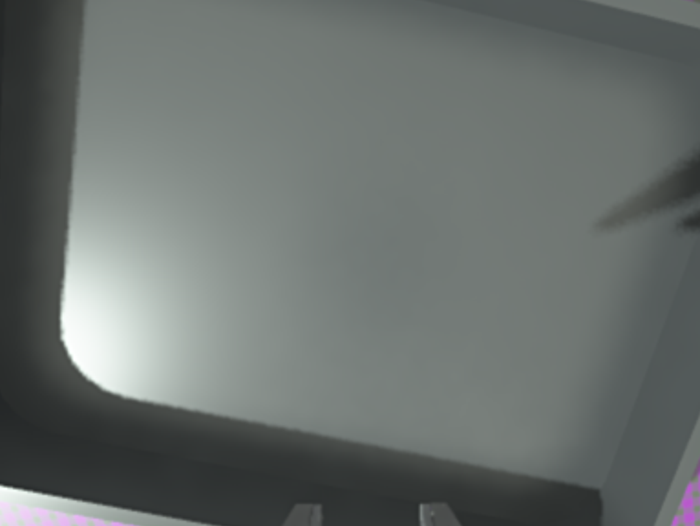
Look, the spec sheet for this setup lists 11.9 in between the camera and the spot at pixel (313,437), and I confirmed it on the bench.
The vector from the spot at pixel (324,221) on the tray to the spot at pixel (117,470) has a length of 6.6 in.
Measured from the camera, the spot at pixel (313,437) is 11.9 in away.
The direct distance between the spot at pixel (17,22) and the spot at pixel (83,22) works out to 1.2 in.
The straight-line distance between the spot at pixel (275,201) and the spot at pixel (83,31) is 4.5 in.
